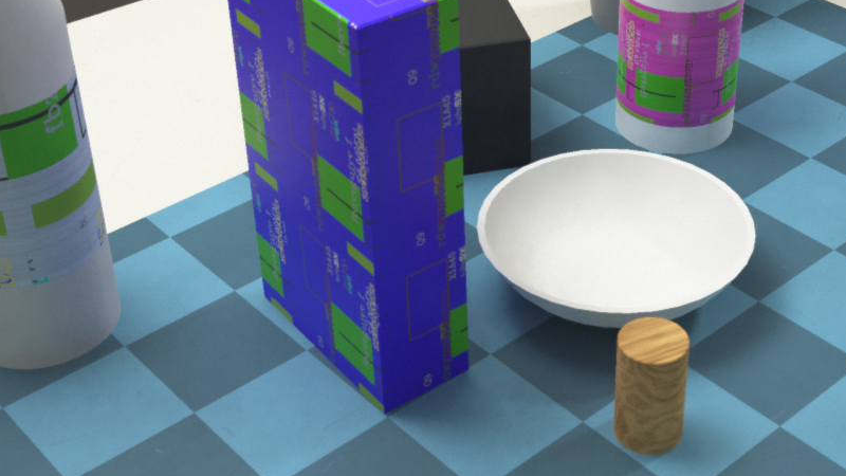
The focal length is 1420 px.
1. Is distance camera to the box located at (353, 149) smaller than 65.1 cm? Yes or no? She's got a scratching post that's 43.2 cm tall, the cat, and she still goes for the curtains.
yes
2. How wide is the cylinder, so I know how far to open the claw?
Maybe 2.5 cm.
